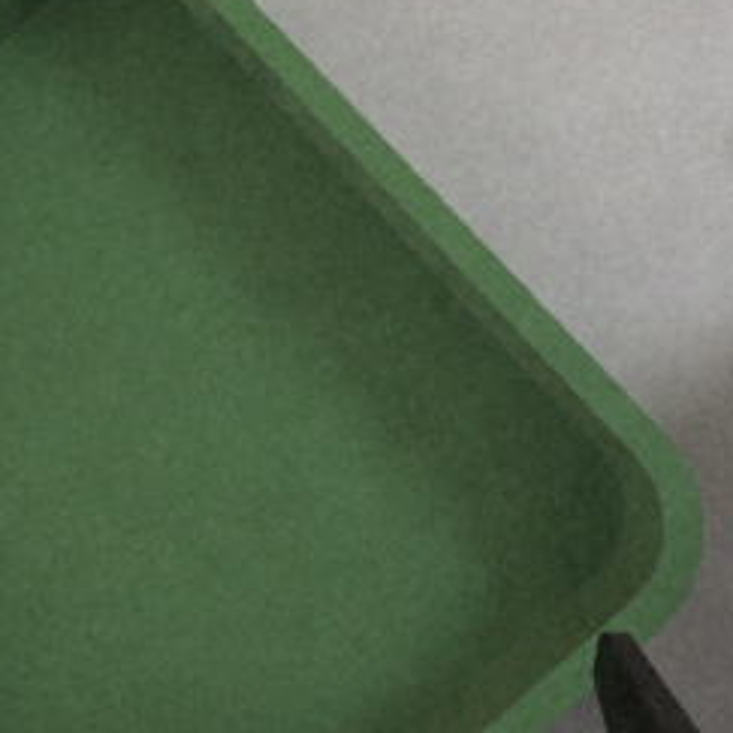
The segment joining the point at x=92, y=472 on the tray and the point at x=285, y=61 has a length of 3.9 in.
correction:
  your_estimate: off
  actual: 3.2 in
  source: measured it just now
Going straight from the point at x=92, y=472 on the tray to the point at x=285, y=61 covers 3.2 in.
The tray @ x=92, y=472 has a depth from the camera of 6.2 in.
